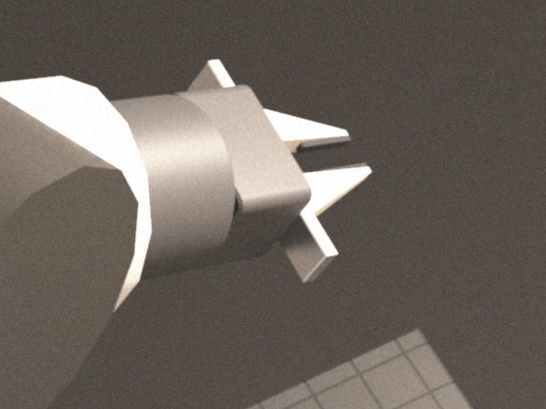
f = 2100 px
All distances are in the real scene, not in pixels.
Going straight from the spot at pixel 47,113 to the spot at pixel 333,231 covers 132.7 centimetres.
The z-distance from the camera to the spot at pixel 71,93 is 65.4 centimetres.
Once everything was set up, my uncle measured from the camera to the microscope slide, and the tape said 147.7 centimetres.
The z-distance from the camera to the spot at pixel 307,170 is 200.2 centimetres.
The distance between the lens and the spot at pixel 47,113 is 64 centimetres.
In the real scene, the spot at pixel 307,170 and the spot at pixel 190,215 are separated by 132.9 centimetres, point to point.
